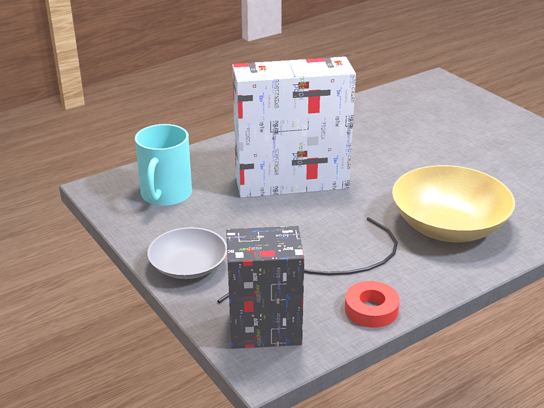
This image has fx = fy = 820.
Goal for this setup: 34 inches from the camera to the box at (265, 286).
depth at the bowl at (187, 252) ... 44.1 inches
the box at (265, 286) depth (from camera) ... 36.2 inches
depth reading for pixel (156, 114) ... 138.9 inches
